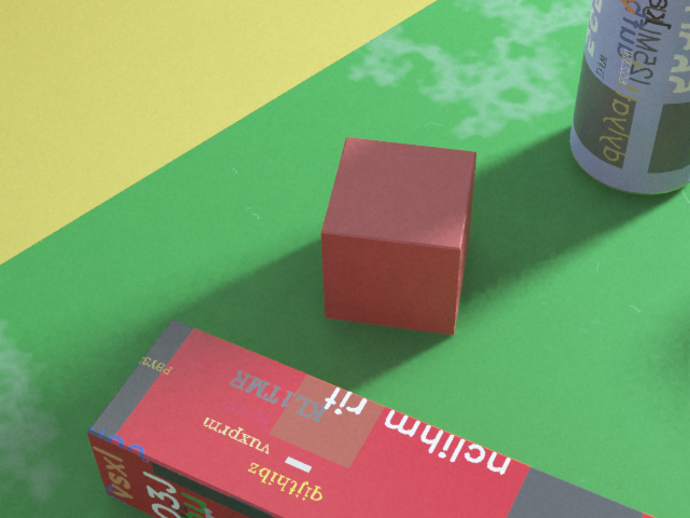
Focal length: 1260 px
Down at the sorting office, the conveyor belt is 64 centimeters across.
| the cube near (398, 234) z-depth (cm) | 41 |
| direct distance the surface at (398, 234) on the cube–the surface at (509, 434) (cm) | 8 |
